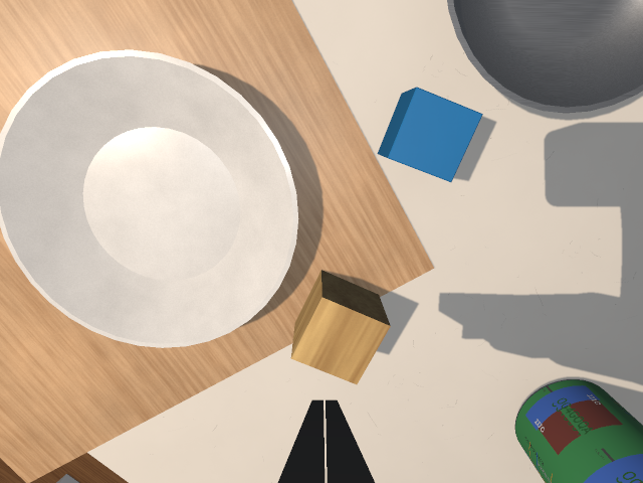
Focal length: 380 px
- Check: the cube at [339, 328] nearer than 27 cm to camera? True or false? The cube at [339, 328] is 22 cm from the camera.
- true
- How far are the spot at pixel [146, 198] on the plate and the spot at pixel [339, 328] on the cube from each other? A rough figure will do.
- 14 cm
